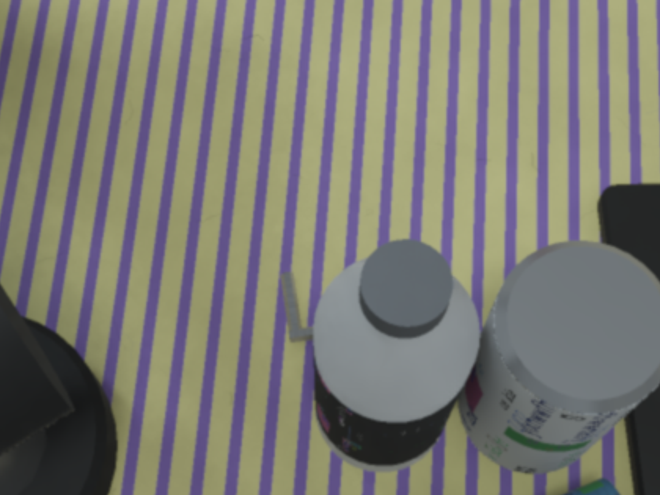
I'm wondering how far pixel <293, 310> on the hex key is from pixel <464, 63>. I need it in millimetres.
roughly 161 millimeters
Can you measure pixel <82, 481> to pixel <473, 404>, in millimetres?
roughly 167 millimeters
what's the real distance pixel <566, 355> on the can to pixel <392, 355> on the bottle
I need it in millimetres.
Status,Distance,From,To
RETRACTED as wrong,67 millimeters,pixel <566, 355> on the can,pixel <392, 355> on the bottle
roughly 66 millimeters
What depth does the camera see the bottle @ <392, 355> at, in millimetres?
roughly 378 millimeters
